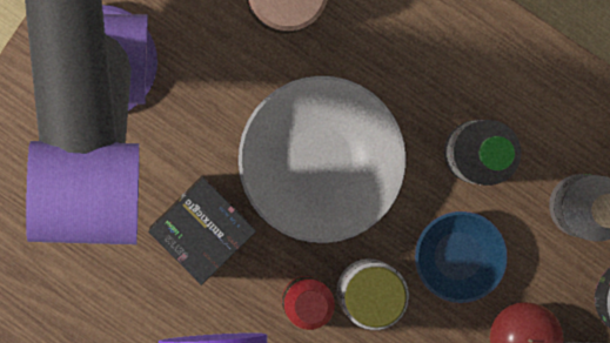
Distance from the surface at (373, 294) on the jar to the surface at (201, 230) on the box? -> 0.18m
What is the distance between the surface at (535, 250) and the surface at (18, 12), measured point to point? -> 0.83m
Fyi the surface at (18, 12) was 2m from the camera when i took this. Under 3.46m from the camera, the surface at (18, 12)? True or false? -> True
